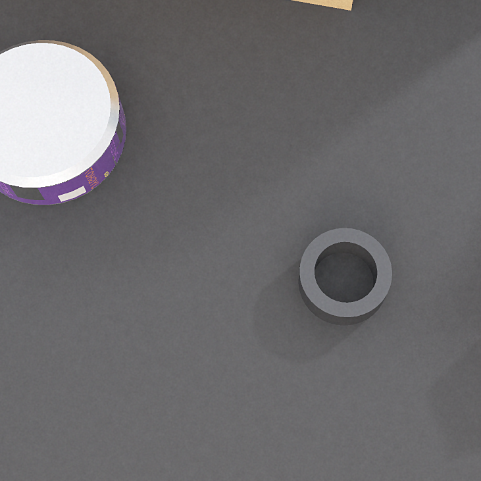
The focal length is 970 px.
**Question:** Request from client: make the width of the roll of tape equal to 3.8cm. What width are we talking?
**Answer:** 4.6cm

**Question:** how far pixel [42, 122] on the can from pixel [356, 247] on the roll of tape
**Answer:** 17.5cm

